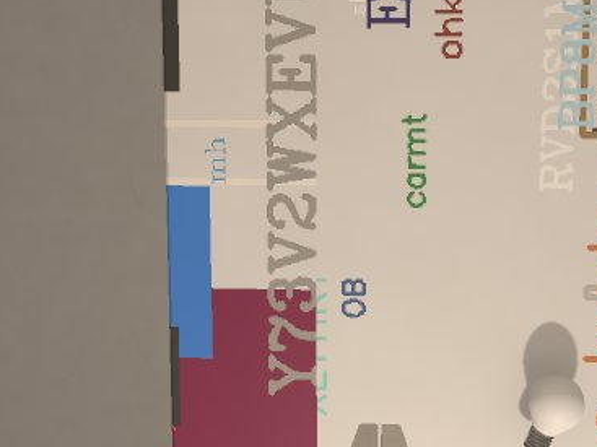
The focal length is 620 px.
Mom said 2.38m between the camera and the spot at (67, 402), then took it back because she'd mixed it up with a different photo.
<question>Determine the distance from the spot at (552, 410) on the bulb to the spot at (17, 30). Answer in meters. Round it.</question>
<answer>1.17</answer>
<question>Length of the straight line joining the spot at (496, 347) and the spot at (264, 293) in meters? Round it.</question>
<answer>0.13</answer>
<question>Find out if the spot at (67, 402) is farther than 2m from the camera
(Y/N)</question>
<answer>N</answer>
